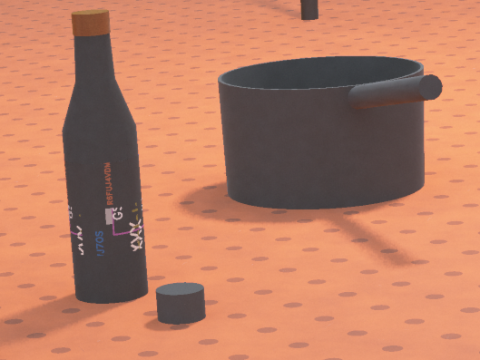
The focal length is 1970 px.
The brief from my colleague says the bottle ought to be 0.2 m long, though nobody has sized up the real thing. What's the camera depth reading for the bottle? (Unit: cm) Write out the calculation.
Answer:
Actual size ≈ 23.3 cm
Edges: (89, 10), (113, 302)
Apparent size = √((113 − 89)² + (302 − 10)²) = 293 px
Distance from the camera = focal length × actual size / apparent size = 1970 × 23.3 / 293 = 156.7 cm
